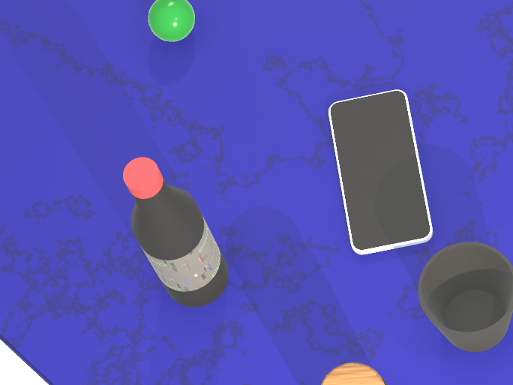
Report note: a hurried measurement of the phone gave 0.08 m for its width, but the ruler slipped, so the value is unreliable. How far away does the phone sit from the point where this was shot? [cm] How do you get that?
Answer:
True size ~ 7.5 cm
Edges: (340, 179), (420, 164)
Apparent size = sqrt((420 - 340)**2 + (179 - 164)**2) = 81 px
Focal length ~ 2120 px
Distance from the camera = focal length * true size / apparent size = 2120 * 7.5 / 81 = 196.3 cm
